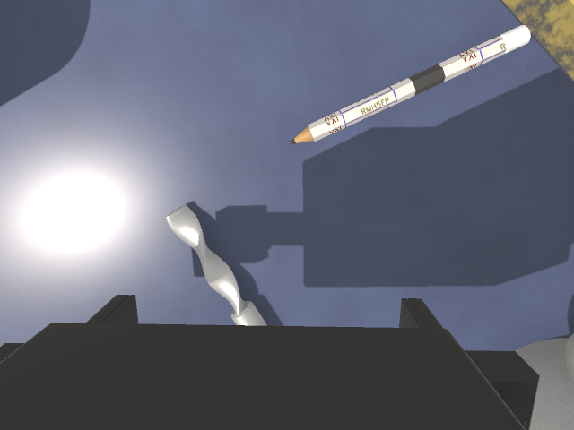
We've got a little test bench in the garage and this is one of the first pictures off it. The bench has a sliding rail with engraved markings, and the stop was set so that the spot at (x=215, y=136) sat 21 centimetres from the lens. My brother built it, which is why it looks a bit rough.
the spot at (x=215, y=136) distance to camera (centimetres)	21
